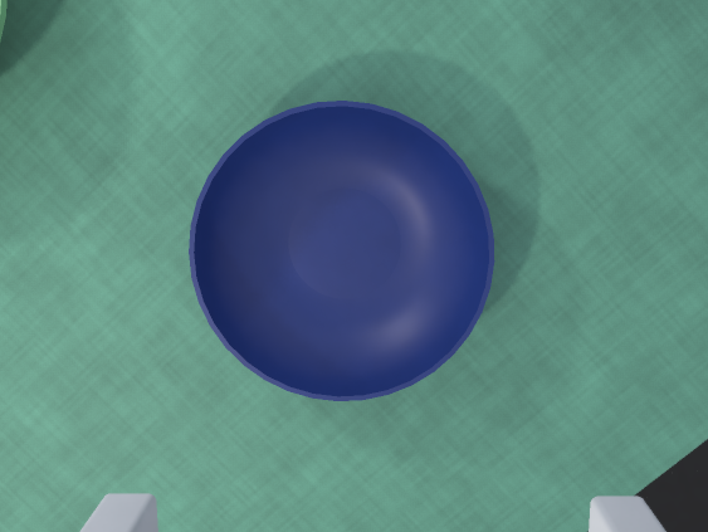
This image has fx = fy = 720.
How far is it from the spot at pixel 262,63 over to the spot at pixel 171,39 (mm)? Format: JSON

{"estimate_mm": 56}

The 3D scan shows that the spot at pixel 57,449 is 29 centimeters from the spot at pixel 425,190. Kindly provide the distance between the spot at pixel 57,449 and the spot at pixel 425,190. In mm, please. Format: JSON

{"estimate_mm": 290}

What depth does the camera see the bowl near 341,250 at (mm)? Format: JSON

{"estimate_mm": 431}

